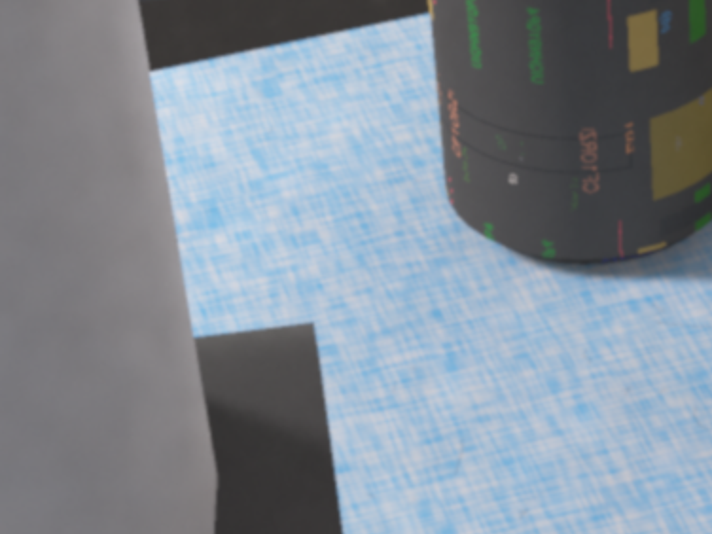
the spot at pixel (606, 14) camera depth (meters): 0.741
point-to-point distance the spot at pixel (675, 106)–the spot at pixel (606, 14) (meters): 0.036
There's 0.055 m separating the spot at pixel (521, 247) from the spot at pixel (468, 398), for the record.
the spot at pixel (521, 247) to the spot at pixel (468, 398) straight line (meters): 0.055
